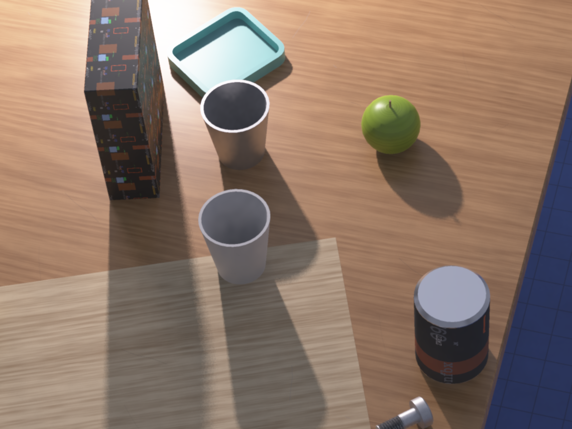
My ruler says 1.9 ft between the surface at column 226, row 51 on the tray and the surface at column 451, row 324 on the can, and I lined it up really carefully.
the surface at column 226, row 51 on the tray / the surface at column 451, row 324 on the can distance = 1.9 ft.
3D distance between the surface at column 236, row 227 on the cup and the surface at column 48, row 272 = 0.7 ft.
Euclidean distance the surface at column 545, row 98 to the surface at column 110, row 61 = 1.8 ft.
